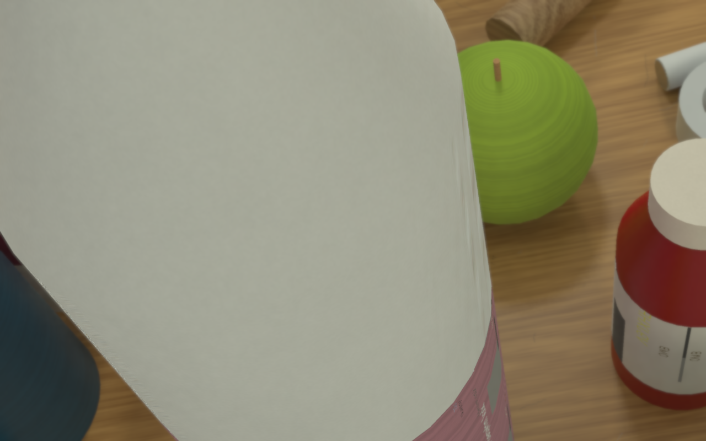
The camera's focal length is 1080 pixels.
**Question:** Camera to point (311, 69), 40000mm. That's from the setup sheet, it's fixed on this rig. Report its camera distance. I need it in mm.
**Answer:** That 40000mm doesn't fit this picture. I'd estimate 159mm.

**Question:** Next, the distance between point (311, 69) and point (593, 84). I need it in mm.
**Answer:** 333mm

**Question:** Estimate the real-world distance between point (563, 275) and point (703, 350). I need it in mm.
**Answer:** 86mm

